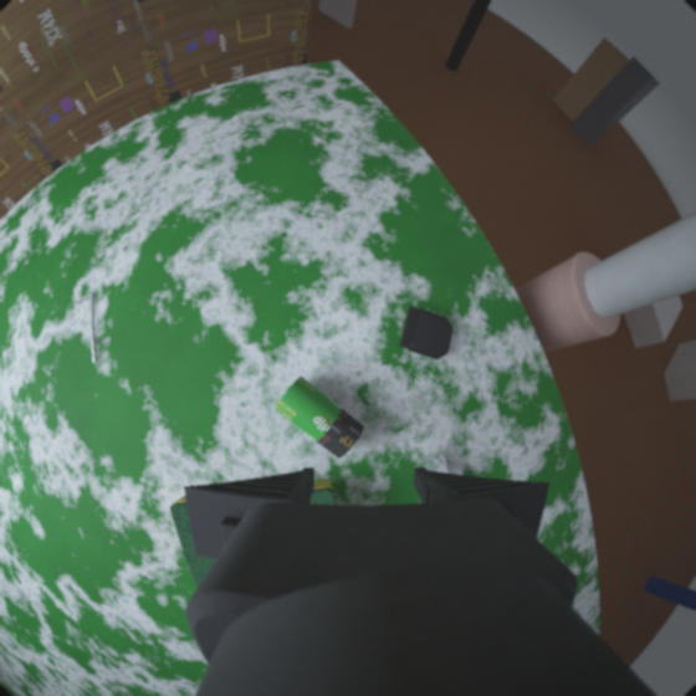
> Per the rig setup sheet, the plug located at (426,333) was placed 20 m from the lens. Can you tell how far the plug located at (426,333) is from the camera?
It looks closer to 20.2 cm, so I'd double-check that 20 m.
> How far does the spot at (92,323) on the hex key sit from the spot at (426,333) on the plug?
25.7 cm or so.
